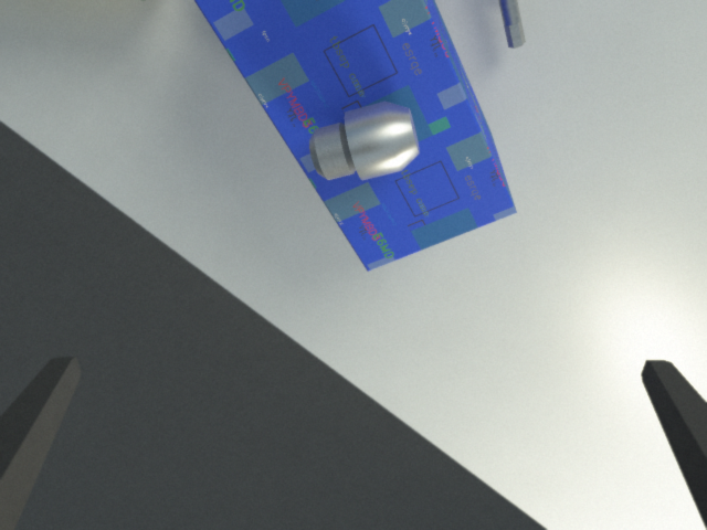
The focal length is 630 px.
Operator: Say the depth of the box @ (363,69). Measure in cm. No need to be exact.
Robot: 21
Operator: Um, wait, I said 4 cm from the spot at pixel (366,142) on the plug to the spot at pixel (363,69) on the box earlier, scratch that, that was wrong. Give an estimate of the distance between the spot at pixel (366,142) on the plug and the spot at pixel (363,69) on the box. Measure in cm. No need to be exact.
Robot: 3
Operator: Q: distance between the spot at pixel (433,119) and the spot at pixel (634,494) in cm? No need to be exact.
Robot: 38
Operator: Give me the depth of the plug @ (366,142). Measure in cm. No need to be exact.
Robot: 20
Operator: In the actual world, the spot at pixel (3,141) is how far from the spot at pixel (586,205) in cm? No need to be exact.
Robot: 120
